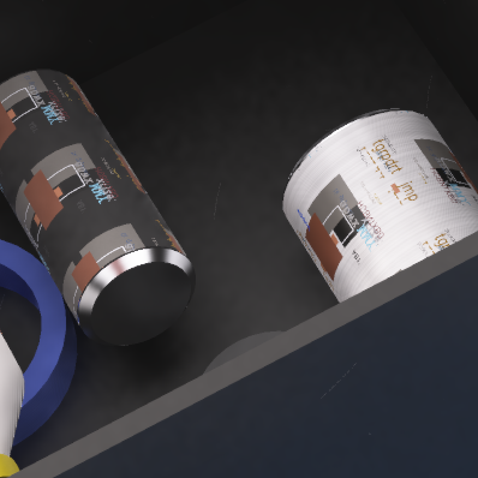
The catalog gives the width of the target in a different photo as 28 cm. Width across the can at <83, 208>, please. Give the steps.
Distance from the camera ≈ 115.4 cm
Edge pixels: (29, 237), (135, 176)
Span in the image = √((135 - 29)² + (237 - 176)²) = 122 px
Focal length ≈ 2720 px
Real span = distance from the camera · span in the image / focal length = 115.4 · 122 / 2720 = 5.2 cm
